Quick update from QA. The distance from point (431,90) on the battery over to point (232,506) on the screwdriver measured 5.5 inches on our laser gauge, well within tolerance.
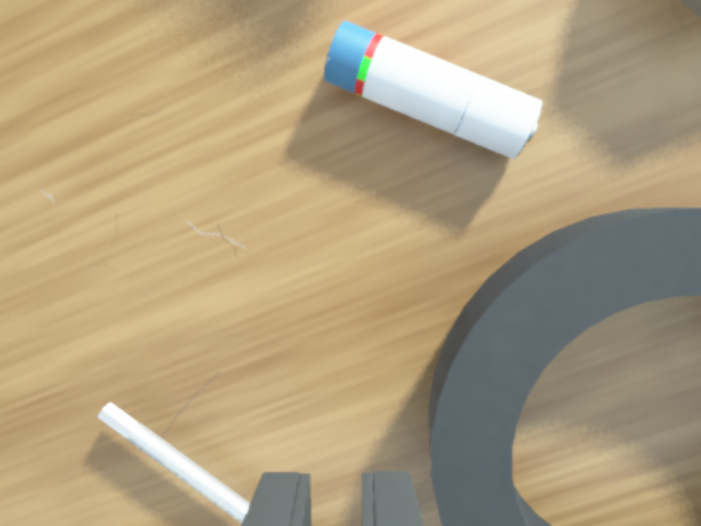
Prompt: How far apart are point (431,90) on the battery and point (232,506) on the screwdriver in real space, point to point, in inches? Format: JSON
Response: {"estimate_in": 5.5}

